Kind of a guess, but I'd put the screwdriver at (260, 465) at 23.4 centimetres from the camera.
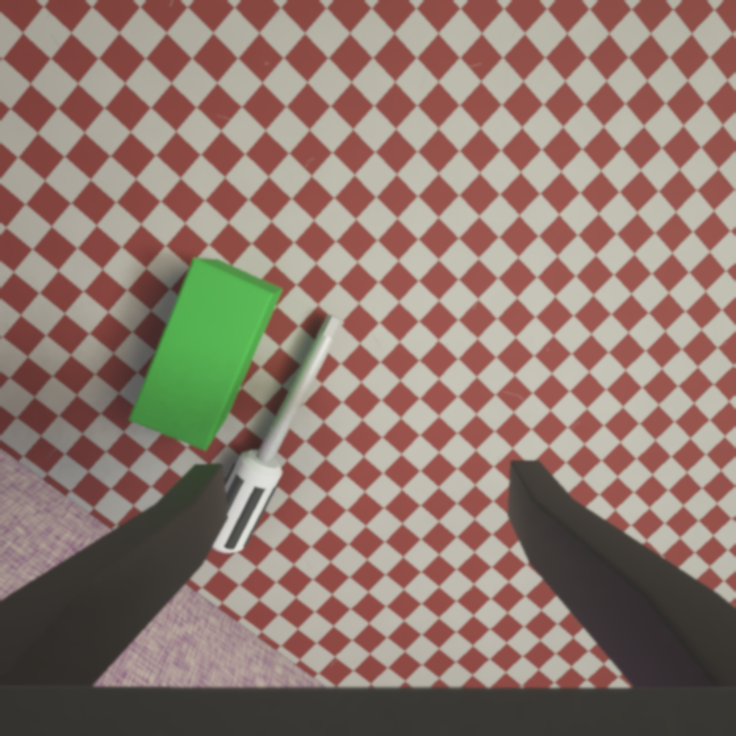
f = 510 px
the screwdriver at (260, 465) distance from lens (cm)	25.2
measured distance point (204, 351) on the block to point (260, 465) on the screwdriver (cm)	7
